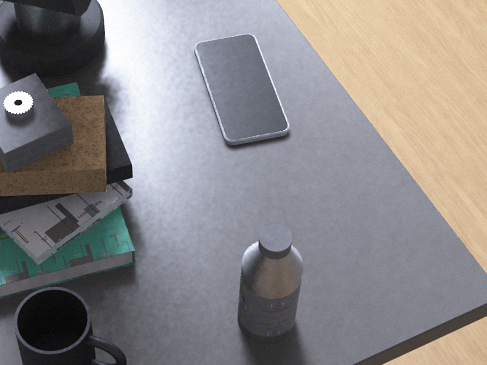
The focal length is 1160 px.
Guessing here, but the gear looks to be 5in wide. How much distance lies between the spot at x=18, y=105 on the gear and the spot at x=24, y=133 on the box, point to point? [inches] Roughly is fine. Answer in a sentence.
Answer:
The segment joining the spot at x=18, y=105 on the gear and the spot at x=24, y=133 on the box has a length of 1in.
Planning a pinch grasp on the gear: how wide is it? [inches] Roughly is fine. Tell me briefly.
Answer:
The true width of the gear is 1in.
